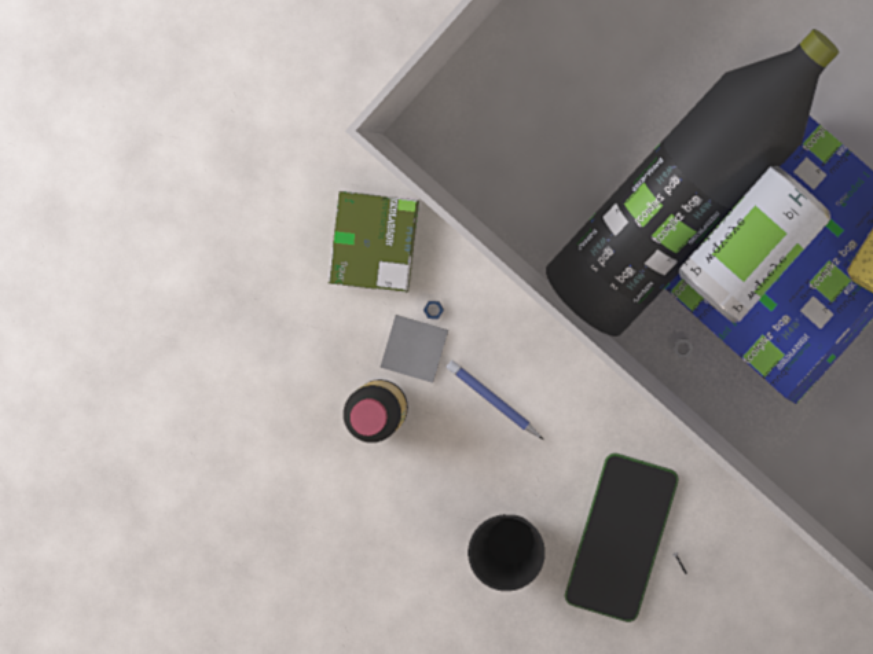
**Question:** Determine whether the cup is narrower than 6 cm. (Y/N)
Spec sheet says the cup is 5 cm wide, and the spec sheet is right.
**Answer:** Y

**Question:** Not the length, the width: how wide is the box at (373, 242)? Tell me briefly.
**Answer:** The box at (373, 242) measures 5 cm across.

